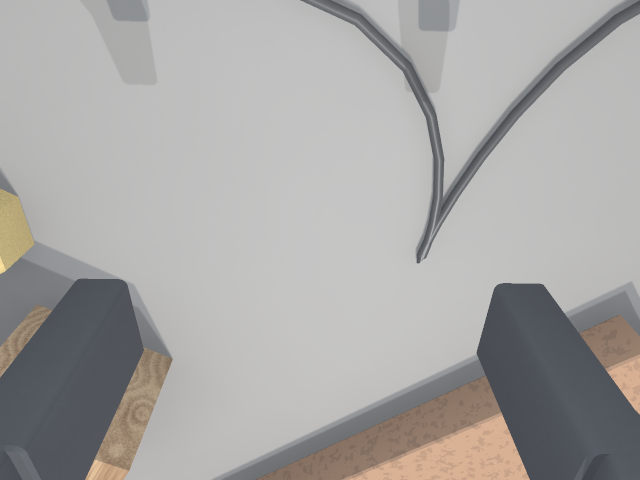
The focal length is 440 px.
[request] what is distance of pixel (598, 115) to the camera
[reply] About 135 millimeters.
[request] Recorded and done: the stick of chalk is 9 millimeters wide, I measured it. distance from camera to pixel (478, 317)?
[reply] About 175 millimeters.
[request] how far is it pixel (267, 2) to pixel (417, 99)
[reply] About 50 millimeters.
